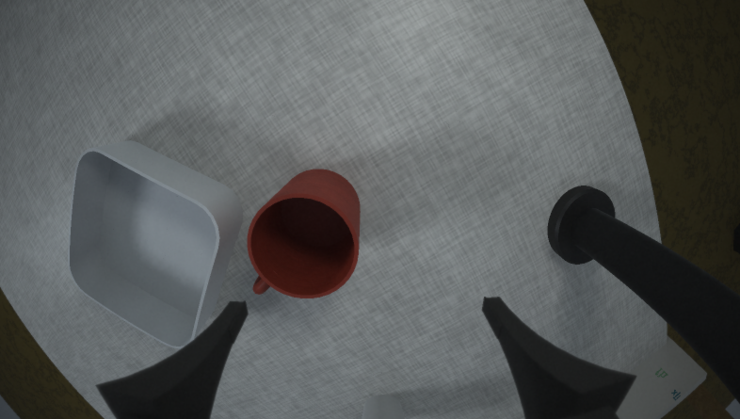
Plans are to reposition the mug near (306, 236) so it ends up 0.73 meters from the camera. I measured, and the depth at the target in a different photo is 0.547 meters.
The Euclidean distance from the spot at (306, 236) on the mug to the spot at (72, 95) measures 0.352 meters.
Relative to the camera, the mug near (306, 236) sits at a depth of 0.339 meters.
